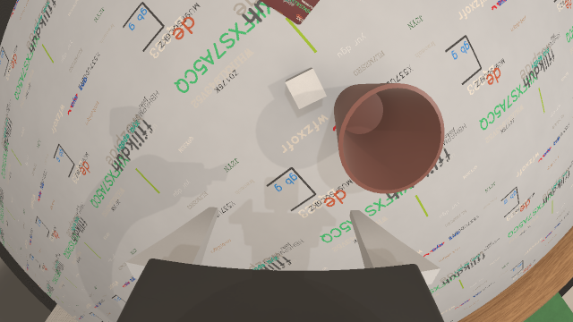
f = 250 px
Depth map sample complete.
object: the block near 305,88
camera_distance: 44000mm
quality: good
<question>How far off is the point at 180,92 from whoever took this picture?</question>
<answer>246mm.</answer>
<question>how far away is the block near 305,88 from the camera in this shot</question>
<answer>I think there's been a mix-up: it looks like 215mm, not 44000mm.</answer>
